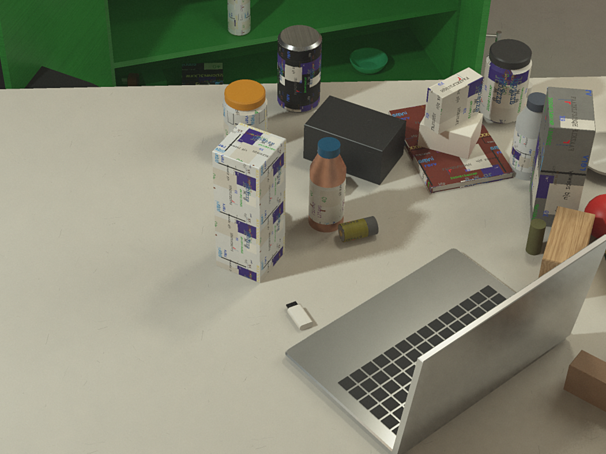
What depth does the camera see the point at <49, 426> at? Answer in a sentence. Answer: The distance from the camera to the point at <49, 426> is 5 ft.
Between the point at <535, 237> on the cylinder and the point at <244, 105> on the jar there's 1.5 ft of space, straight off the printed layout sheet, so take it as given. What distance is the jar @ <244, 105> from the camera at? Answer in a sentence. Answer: The jar @ <244, 105> is at a depth of 6.1 ft.
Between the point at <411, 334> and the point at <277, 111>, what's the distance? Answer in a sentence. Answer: Going straight from the point at <411, 334> to the point at <277, 111> covers 1.7 ft.
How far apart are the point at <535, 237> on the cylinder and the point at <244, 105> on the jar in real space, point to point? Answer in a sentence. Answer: A string stretched from the point at <535, 237> on the cylinder to the point at <244, 105> on the jar would measure 1.5 ft.
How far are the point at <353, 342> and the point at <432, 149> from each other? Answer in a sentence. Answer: The vector from the point at <353, 342> to the point at <432, 149> has a length of 1.3 ft.
